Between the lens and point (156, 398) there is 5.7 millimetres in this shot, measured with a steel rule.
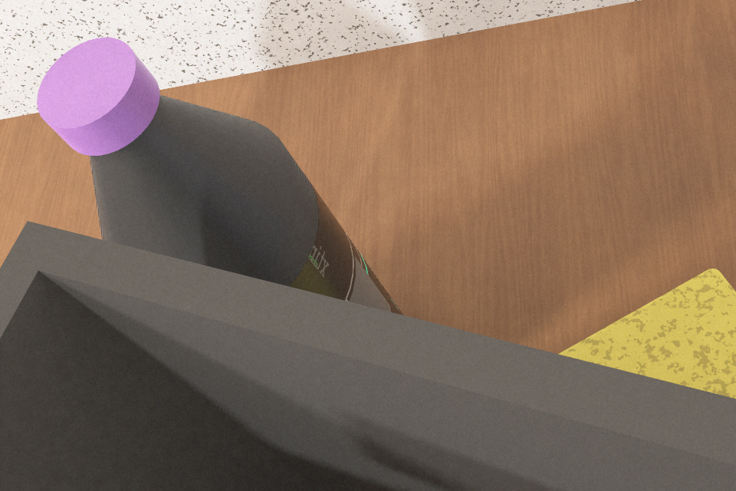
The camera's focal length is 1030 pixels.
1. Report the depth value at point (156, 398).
About 279 millimetres, going by the photo. Is 5.7 millimetres a typo?
